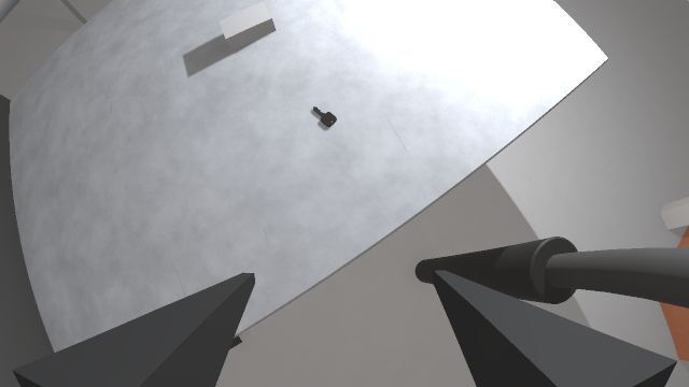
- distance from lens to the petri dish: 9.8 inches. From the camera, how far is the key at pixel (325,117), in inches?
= 16.7
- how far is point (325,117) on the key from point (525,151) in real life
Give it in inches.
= 47
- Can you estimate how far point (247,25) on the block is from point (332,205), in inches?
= 12.3
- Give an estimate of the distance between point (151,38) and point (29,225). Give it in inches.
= 17.5
